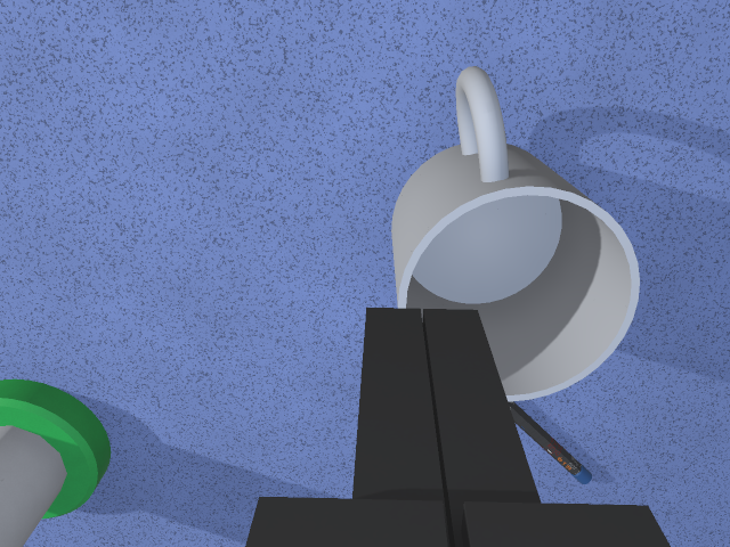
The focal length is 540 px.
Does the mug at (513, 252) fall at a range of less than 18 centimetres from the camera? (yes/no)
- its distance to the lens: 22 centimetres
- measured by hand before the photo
no
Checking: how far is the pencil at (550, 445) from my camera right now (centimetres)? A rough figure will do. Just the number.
26
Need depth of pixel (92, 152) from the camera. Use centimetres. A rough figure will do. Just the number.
21
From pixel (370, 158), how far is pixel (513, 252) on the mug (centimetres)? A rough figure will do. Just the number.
7
